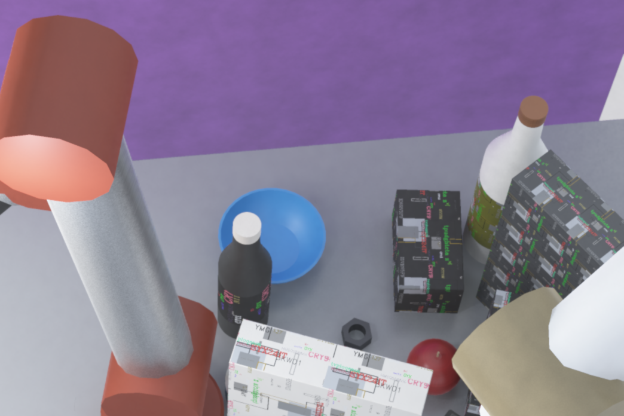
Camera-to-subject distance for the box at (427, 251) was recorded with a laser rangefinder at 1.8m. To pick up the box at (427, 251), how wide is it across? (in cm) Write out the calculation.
Distance from the camera ≈ 180.0 cm (from the question)
Edge pixels: (392, 252), (462, 250)
Size in the image = √((462 - 392)² + (252 - 250)²) = 70 px
Focal length ≈ 1810 px
Actual size = distance from the camera × size in the image / focal length = 180.0 × 70 / 1810 = 7.0 cm
